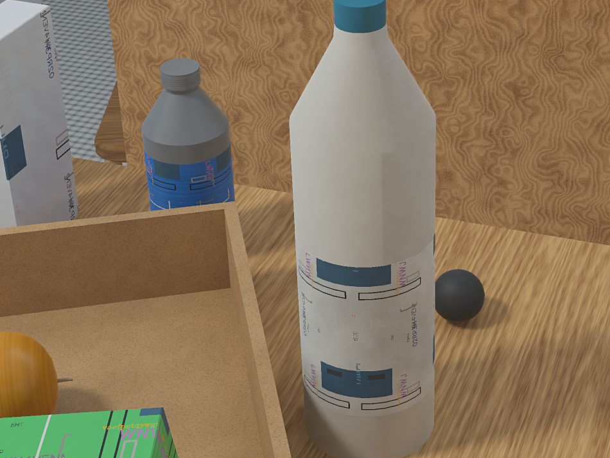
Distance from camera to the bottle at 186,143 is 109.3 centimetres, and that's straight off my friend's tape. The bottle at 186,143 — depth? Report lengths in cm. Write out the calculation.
Distance from the camera ≈ 109.3 cm (as stated)
Answer: 109.3 cm
